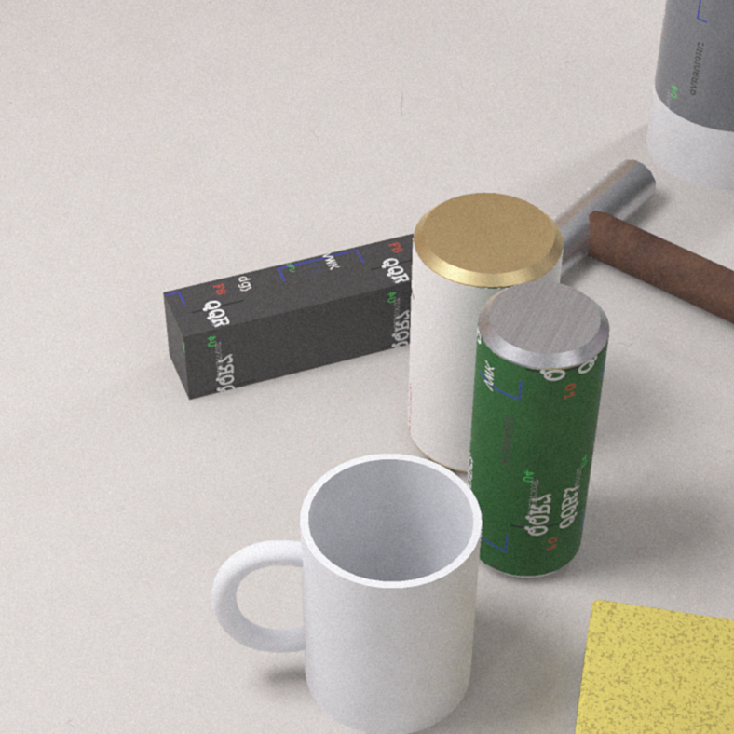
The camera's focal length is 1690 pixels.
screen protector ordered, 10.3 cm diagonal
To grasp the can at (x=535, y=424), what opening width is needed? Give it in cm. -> Roughly 5.1 cm
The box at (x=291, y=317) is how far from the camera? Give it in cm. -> Roughly 83.1 cm
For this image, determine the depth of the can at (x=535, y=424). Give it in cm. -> Roughly 68.8 cm
